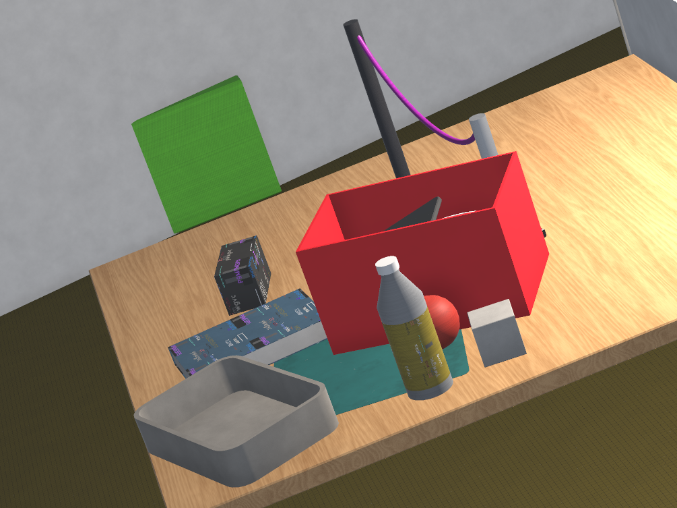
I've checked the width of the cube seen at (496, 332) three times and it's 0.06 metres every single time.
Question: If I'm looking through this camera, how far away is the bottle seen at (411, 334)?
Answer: 3.01 metres.

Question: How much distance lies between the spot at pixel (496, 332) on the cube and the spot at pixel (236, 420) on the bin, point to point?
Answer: 0.4 metres.

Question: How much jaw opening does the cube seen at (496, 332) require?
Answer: 0.06 metres.

